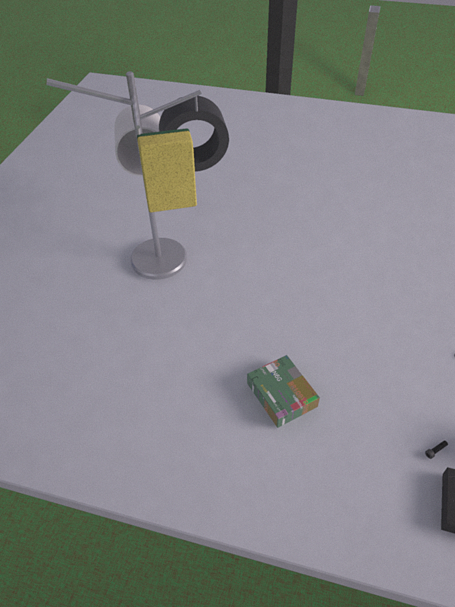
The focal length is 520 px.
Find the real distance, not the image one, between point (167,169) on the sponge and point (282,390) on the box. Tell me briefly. roughly 13.9 inches
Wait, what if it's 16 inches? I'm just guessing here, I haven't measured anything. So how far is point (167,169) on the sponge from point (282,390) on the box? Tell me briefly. Roughly 13.9 inches.
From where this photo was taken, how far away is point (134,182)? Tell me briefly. 45.7 inches, roughly.
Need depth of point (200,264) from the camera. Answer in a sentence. I'd say 38.8 inches.
